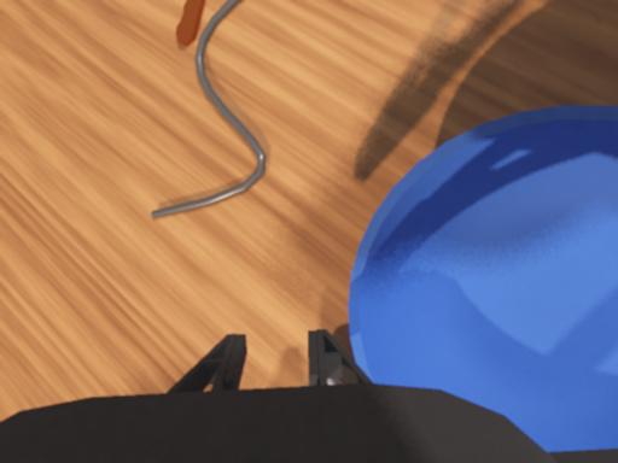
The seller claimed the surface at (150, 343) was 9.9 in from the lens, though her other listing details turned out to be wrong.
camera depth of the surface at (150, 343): 7.4 in
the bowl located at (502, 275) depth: 5 in
